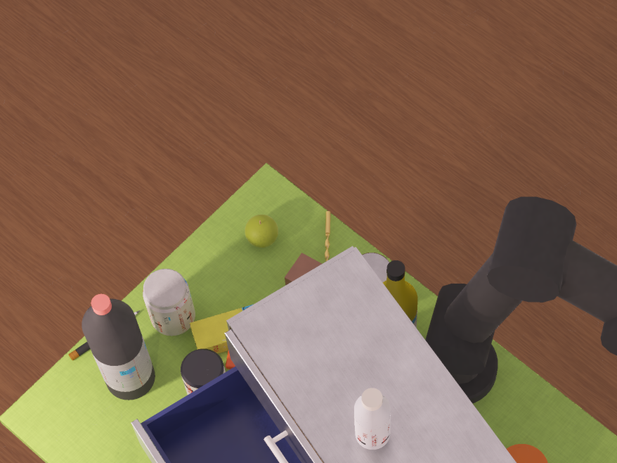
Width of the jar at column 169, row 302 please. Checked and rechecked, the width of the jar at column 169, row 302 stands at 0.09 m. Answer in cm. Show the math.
True span ≈ 9.0 cm (your figure)
There's nothing to calculate: the width is 9.0 cm.
